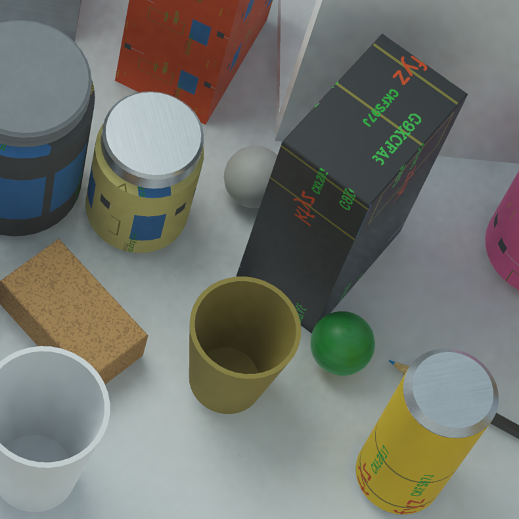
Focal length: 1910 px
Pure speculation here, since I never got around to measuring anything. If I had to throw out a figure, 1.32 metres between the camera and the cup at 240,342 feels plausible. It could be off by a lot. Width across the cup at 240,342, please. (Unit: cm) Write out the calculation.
Distance ≈ 110.4 cm
Edges: (189, 345), (298, 345)
Span in the image = 298 − 189 = 109 px
Actual span = distance × span in the image ÷ focal length = 110.4 × 109 ÷ 1910 = 6.3 cm
